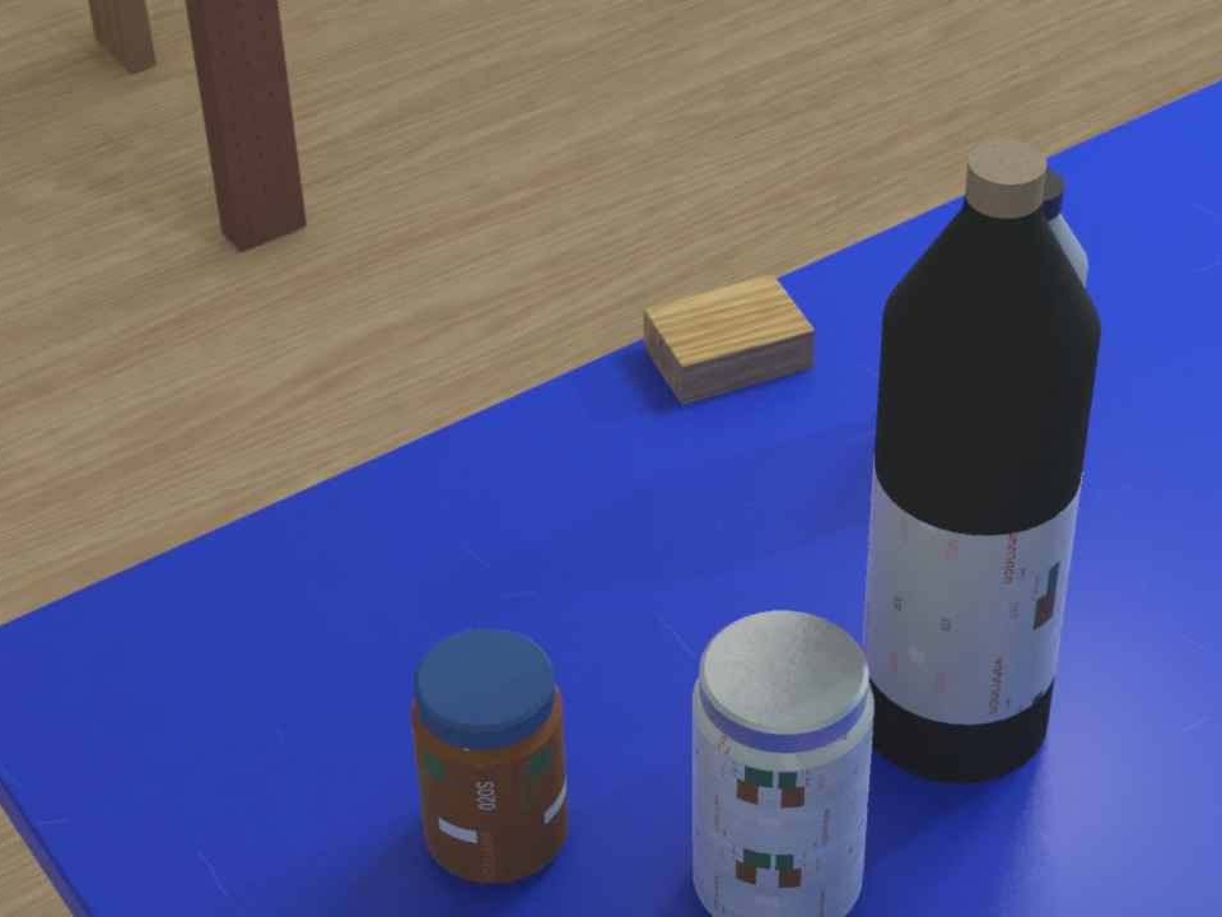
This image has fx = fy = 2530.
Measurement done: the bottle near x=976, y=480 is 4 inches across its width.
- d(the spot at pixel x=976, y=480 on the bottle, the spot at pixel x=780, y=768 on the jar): 7 inches.
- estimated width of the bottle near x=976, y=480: 4 inches.
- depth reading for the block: 63 inches.
